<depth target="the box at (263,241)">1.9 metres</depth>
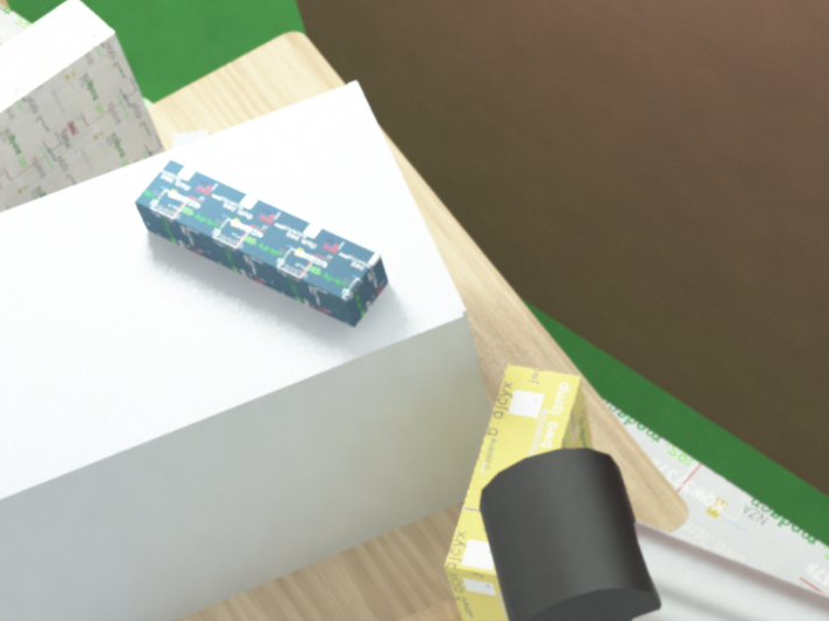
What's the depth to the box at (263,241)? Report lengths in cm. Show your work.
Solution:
Depth = 190.0 cm (given)
Answer: 190.0 cm
